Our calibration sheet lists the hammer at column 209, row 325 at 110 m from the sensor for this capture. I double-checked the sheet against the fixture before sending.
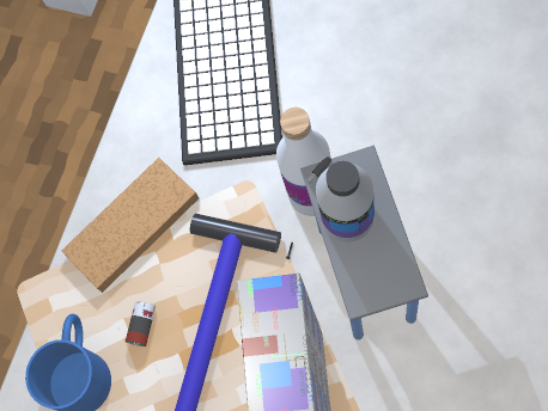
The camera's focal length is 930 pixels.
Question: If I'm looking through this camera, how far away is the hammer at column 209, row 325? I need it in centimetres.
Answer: Roughly 110.4 centimeters. The 110 m figure must have the wrong number or unit.

